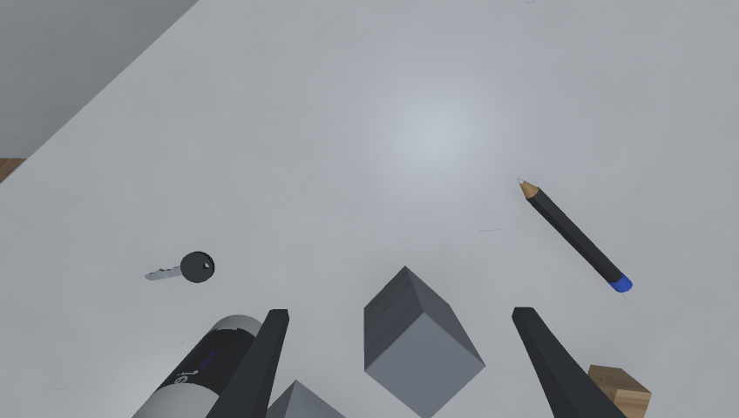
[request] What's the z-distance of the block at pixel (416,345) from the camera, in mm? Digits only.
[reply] 142
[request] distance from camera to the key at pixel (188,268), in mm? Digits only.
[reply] 196
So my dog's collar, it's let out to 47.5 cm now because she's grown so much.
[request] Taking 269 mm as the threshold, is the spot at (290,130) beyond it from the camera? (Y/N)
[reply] N
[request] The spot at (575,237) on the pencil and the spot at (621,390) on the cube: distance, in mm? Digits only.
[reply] 104
